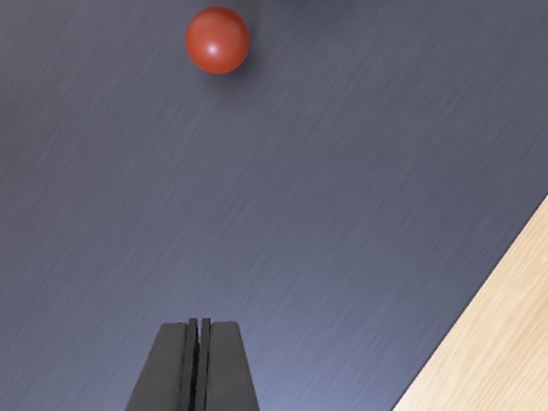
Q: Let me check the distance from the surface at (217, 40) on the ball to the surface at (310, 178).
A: 10 cm
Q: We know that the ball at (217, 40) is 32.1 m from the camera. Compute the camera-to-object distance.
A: That 32.1 m doesn't fit this picture. I'd estimate 32.1 cm.
